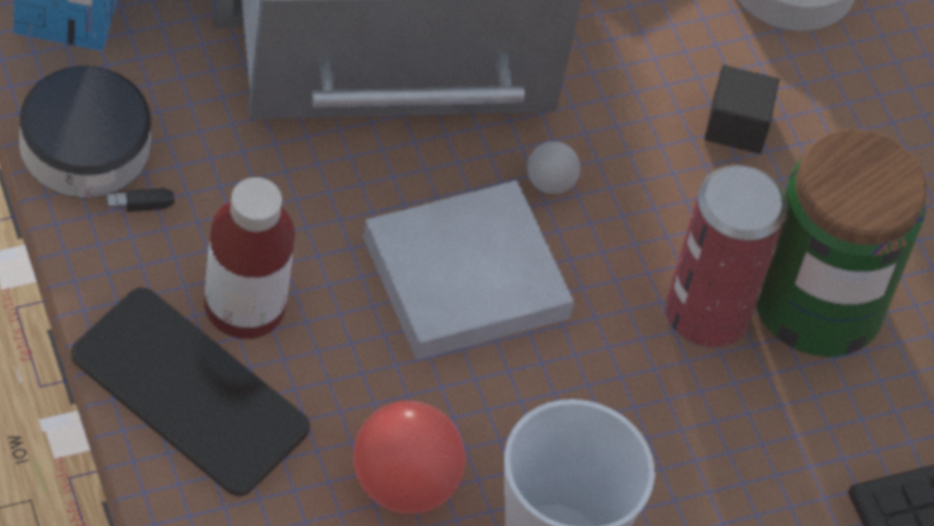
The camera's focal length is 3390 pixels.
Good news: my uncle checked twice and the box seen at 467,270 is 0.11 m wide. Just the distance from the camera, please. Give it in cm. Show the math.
True size ≈ 11.0 cm (as stated)
Edges: (387, 290), (547, 247)
Size in pixels = √((547 − 387)² + (290 − 247)²) = 166 px
Distance from the camera = focal length × true size ÷ size in pixels = 3390 × 11.0 ÷ 166 = 224.6 cm
